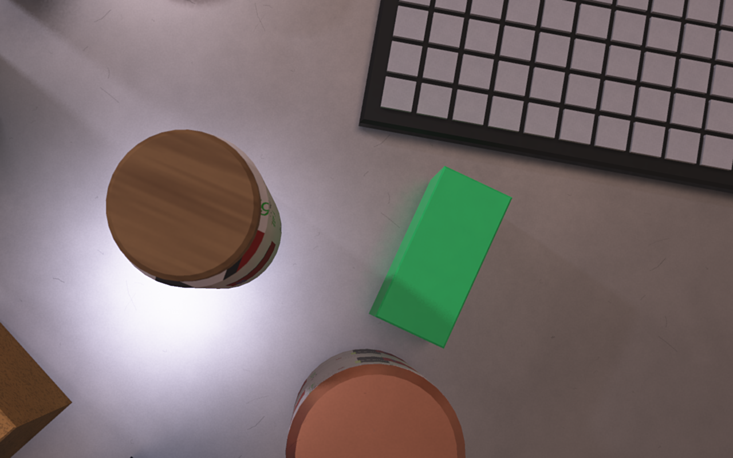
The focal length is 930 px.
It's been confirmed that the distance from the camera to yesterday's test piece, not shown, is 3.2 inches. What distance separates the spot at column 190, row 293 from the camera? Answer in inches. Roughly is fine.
Around 19 inches.
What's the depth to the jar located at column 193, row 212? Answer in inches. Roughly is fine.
Approximately 14 inches.
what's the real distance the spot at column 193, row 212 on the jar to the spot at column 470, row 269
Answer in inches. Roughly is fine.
Approximately 6 inches.
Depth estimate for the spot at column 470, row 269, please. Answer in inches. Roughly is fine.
I'd estimate 17 inches.
